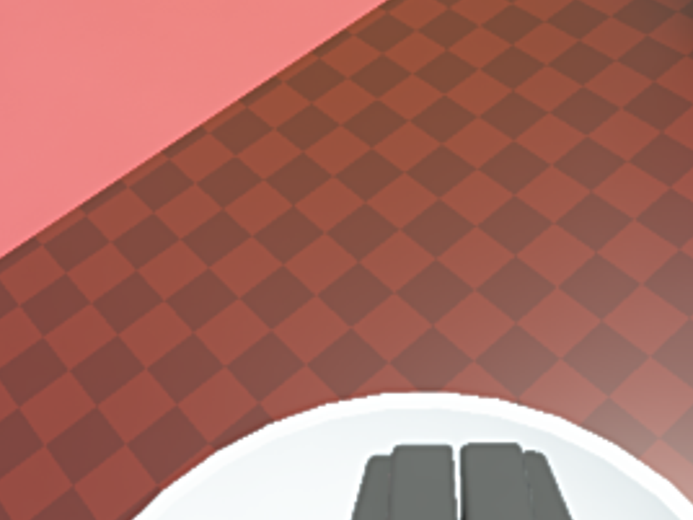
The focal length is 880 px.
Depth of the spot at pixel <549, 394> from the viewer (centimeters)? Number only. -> 17.9
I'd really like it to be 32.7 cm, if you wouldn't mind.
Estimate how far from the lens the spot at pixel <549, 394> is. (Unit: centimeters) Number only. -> 17.9
